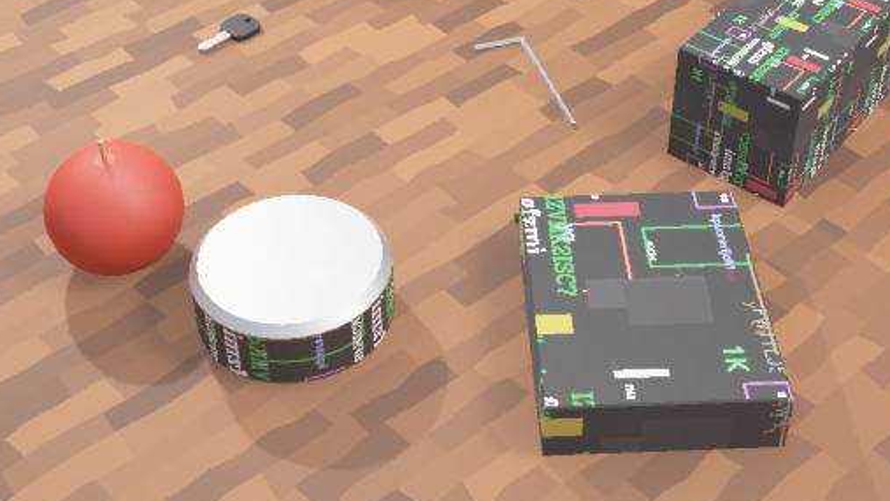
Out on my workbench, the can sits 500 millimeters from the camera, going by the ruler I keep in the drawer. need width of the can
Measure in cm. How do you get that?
Distance from the camera = 50.0 cm (from the question)
Opposite edges: (193, 299), (392, 279)
Apparent span = sqrt((392 - 193)**2 + (299 - 279)**2) = 200 px
Focal length ~ 1390 px
Actual span = distance from the camera * apparent span / focal length = 50.0 * 200 / 1390 = 7.2 cm
